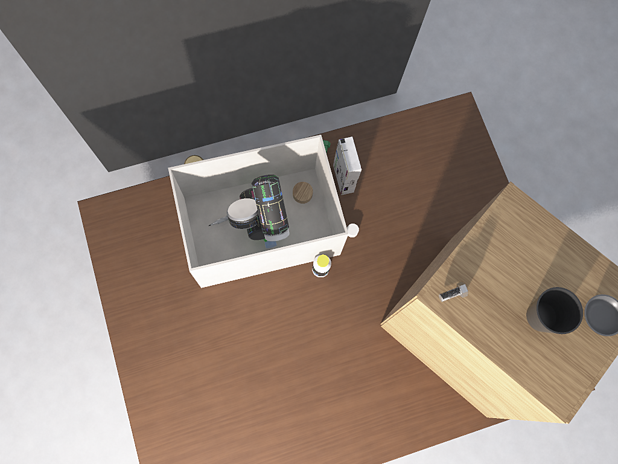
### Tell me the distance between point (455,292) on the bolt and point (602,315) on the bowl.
Around 291 mm, point to point.

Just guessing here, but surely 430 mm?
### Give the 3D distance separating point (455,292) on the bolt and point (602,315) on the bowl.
291 mm

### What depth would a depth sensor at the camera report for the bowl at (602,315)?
Roughly 1215 mm from the viewpoint.

